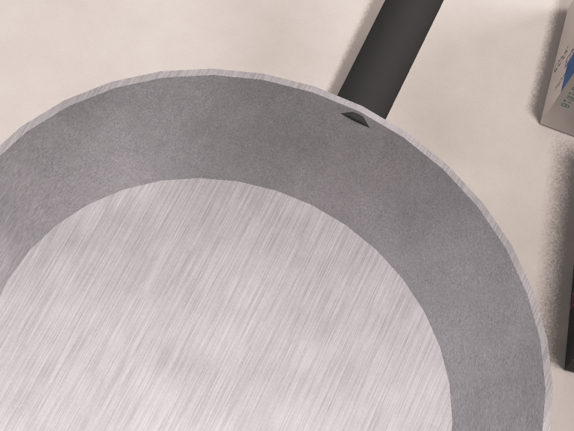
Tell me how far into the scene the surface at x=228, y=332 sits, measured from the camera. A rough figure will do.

75 cm

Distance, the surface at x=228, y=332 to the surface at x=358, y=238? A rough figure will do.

7 cm

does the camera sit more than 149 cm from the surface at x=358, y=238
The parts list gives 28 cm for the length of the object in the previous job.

no

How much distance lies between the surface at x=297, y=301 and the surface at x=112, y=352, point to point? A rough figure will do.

8 cm

